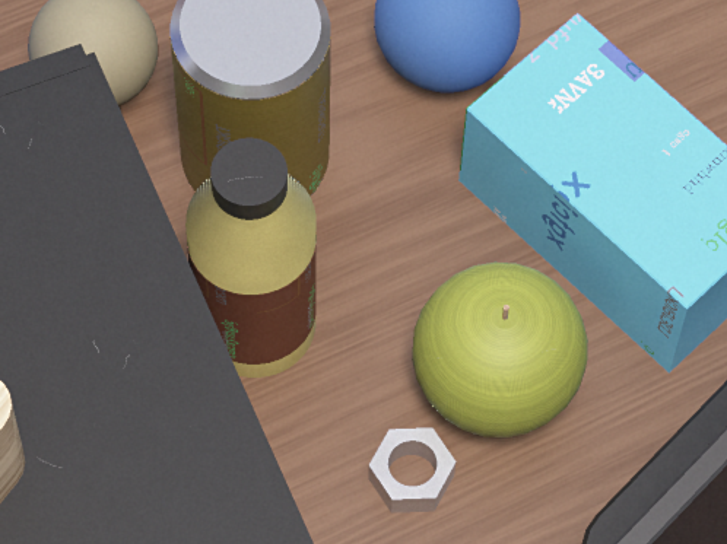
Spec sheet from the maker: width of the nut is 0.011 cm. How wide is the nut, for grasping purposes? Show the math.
0.011 cm can't be right, so I'll go by the picture.
Depth ≈ 125.1 cm
Edge pixels: (369, 472), (454, 468)
Span in the image = √((454 - 369)² + (472 - 468)²) = 85 px
Focal length ≈ 2930 px
Real span = depth · span in the image / focal length = 125.1 · 85 / 2930 = 3.6 cm
